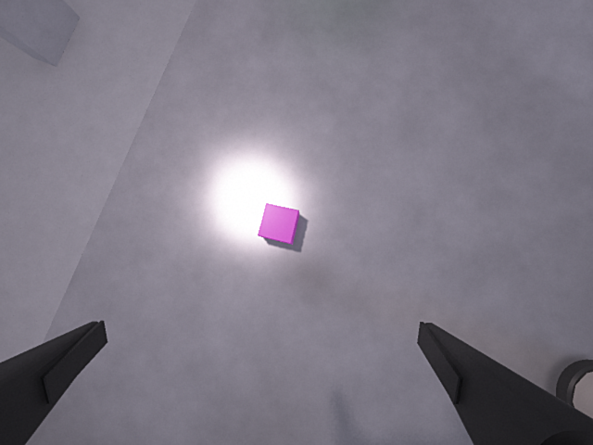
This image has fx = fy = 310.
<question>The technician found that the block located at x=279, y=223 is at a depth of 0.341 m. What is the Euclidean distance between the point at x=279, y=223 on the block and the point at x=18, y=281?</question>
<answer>about 1.265 m</answer>
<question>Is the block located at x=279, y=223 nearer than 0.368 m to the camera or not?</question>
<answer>yes</answer>
